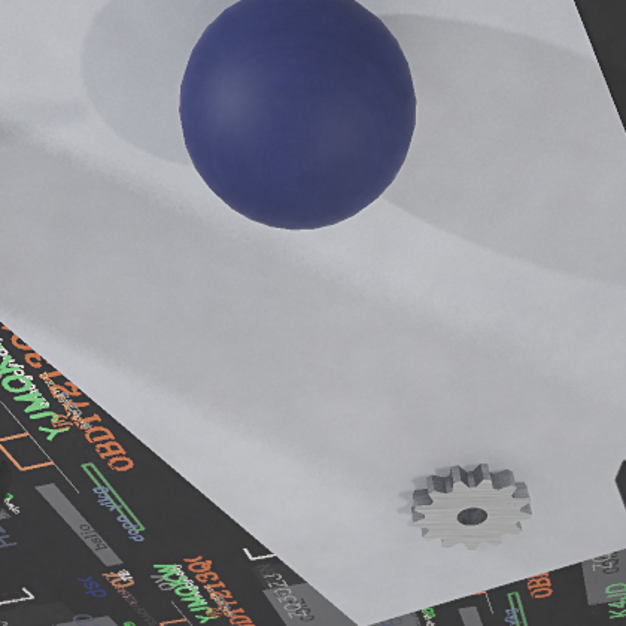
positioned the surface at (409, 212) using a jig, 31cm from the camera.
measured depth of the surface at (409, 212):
31cm
